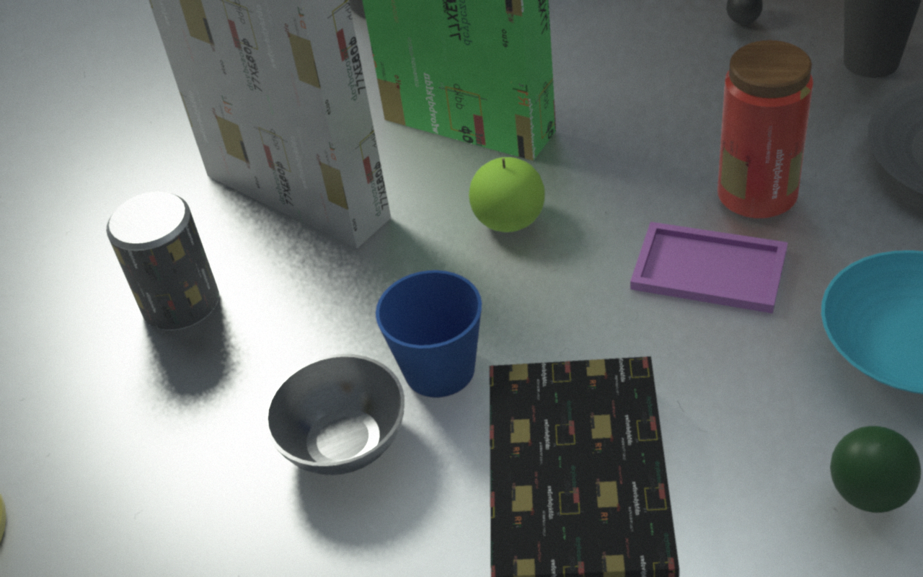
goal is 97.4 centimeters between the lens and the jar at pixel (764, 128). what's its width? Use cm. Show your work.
Distance ≈ 104.1 cm
Endpoints: (722, 123), (806, 134)
Size in pixels = √((806 − 722)² + (134 − 123)²) = 85 px
Focal length ≈ 1180 px
Physical size = distance × size in pixels ÷ focal length = 104.1 × 85 ÷ 1180 = 7.5 cm
